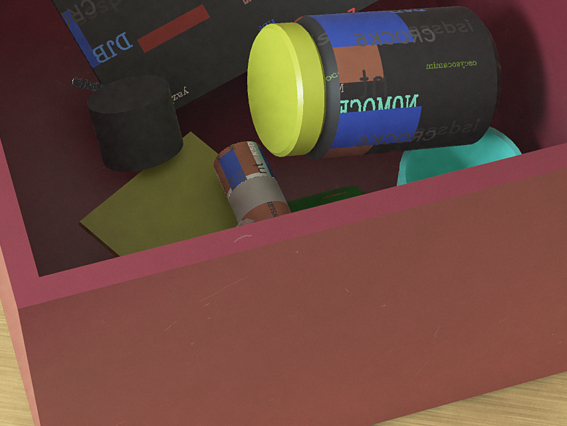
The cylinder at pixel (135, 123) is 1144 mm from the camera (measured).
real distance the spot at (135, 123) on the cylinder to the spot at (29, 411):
191 mm.
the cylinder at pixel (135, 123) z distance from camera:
1144 mm.
